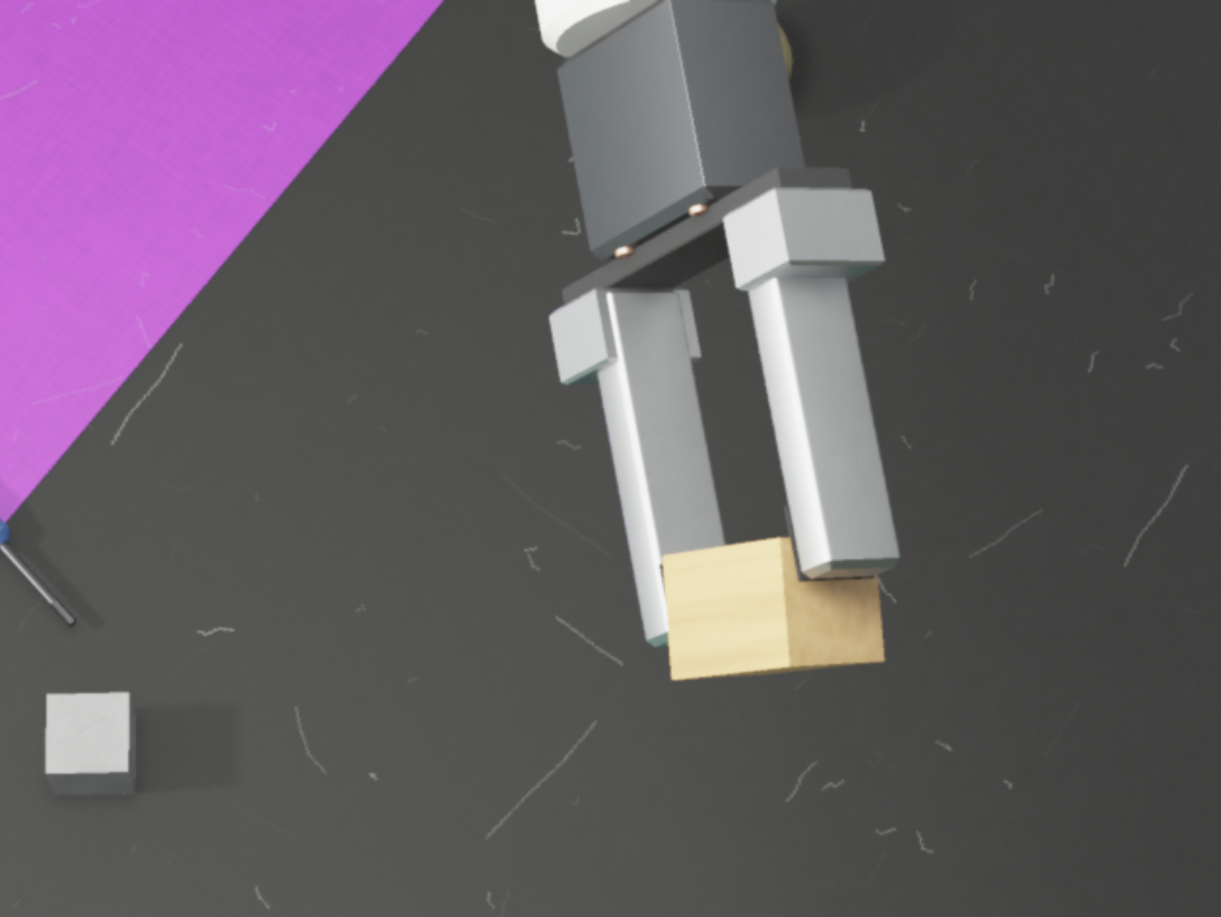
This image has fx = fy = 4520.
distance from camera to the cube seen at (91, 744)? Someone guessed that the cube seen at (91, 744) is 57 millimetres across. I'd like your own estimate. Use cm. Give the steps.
Actual size ≈ 2.9 cm
Edge pixels: (47, 743), (135, 743)
Size in the image = 135 - 47 = 88 px
Distance from the camera = focal length * actual size / size in the image = 4520 * 2.9 / 88 = 149.0 cm
